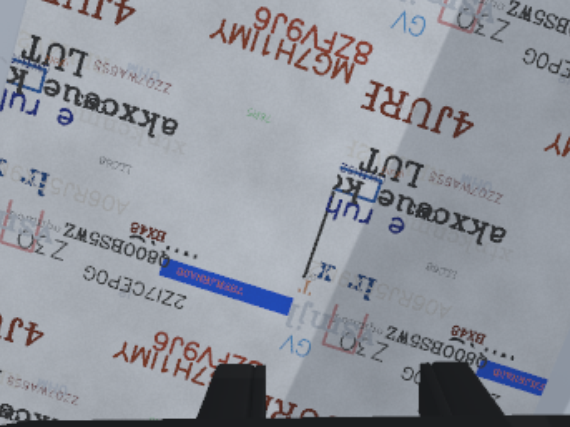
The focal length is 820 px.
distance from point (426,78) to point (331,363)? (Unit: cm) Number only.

10.5

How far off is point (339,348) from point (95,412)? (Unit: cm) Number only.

9.2

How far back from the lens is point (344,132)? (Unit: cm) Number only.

27.6

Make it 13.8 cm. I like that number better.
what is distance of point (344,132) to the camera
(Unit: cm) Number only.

27.6

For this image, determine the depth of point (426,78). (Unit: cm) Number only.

27.1

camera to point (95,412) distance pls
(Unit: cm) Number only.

30.1

